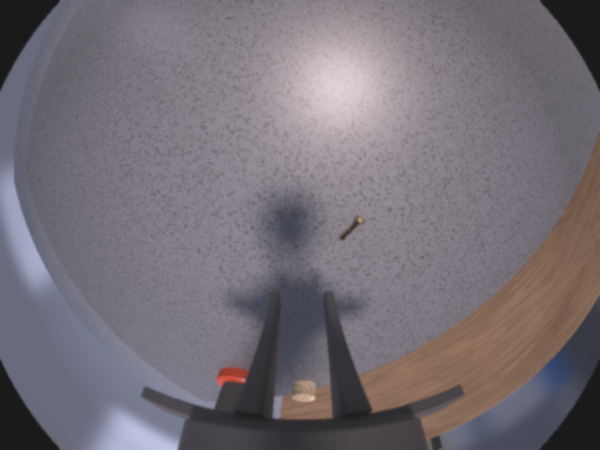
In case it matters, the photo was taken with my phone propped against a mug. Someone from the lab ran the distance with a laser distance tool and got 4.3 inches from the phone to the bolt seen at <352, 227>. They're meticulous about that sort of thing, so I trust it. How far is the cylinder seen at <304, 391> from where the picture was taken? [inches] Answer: 6.5 inches
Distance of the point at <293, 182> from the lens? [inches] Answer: 4.2 inches
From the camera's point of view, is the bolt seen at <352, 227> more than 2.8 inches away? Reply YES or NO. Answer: YES
